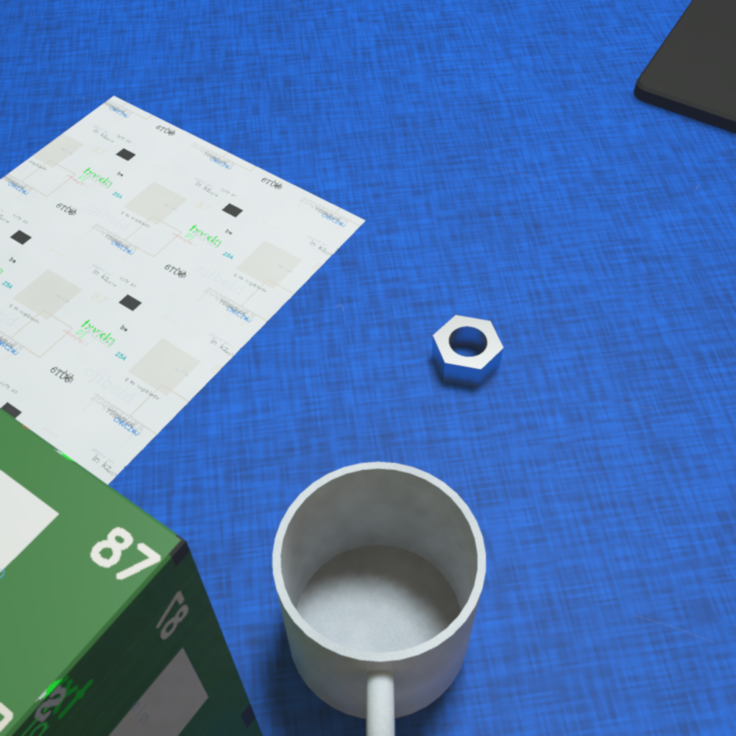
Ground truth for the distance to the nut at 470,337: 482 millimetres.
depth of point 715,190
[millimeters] 558
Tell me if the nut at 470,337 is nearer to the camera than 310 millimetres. No.
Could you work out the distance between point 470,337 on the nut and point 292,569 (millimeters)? 172
